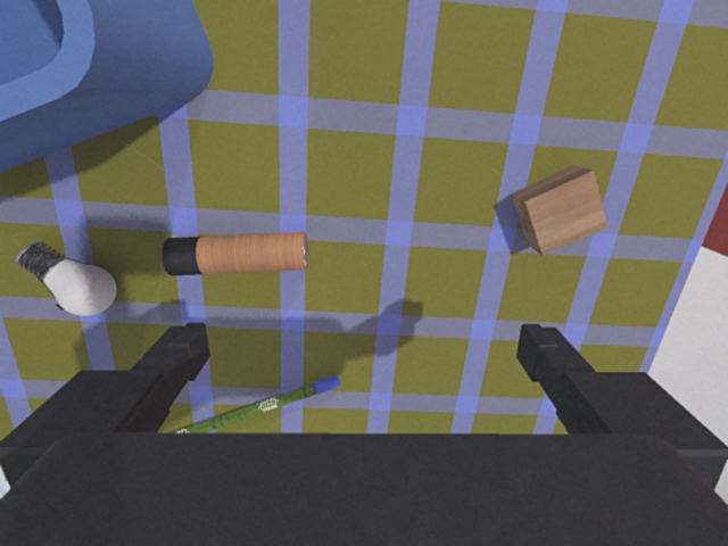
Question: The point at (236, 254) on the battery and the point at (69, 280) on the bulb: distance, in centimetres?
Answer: About 7.6 cm

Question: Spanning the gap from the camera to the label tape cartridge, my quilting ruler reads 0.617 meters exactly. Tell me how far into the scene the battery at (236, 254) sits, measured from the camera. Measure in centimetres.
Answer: About 18.5 cm

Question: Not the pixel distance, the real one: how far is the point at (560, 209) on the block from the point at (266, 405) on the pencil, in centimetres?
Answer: About 18.5 cm

